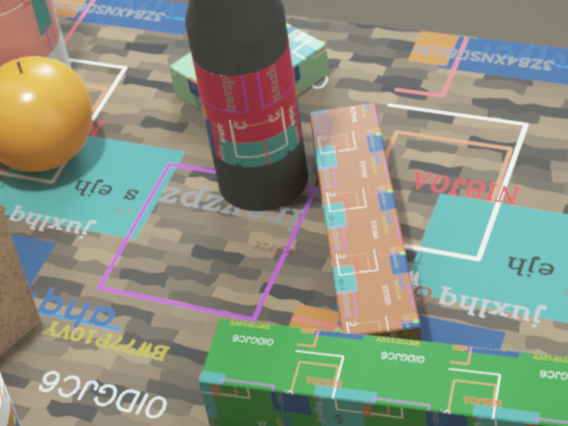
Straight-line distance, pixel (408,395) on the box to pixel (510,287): 13 cm.
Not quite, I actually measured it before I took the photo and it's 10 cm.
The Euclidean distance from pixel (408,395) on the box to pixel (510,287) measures 10 cm.
